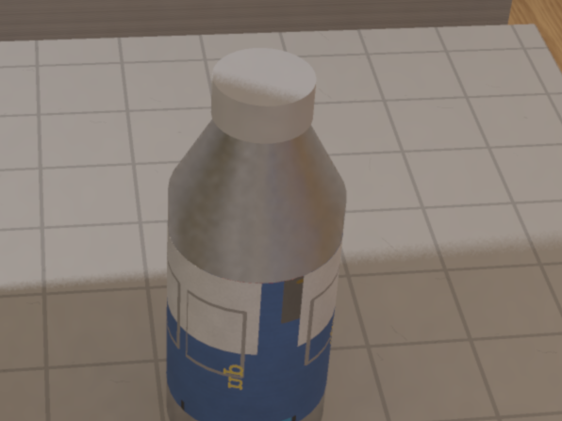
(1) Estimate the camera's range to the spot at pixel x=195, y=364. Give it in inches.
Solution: about 17.5 inches
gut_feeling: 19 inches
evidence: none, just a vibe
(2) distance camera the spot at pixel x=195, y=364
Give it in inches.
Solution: about 17.5 inches
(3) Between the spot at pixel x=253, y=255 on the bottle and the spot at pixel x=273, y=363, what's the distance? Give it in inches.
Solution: about 1.8 inches
